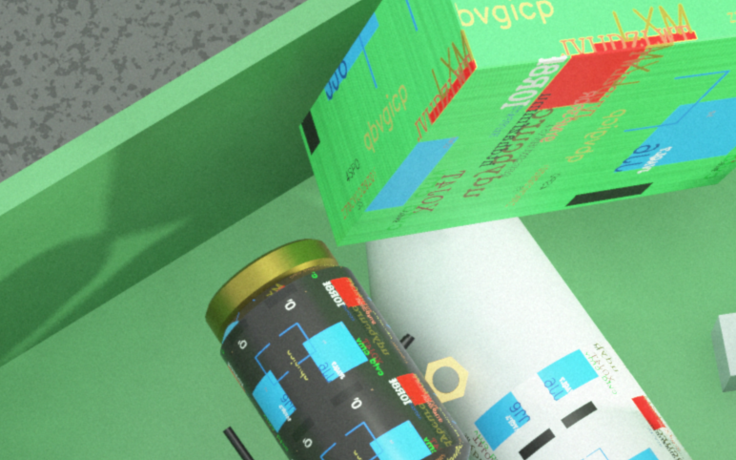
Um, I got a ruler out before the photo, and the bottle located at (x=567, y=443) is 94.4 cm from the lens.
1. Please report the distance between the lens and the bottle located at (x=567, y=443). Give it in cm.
94.4
